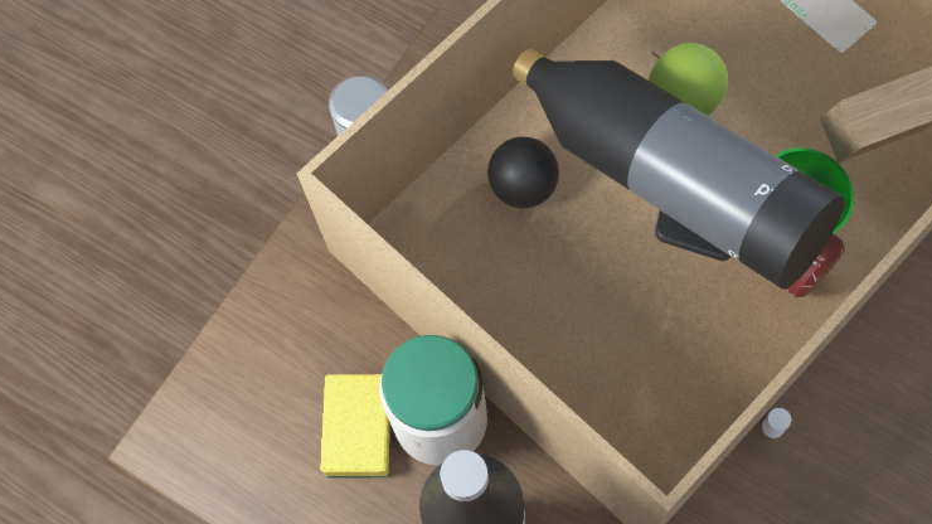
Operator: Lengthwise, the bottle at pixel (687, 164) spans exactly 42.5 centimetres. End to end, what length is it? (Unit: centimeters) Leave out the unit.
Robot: 42.5
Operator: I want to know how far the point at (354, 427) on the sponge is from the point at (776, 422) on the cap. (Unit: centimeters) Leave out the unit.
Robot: 49.4
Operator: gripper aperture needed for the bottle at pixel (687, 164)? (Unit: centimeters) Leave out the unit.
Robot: 11.5
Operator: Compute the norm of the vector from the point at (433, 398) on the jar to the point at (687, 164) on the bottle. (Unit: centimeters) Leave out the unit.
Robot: 37.2
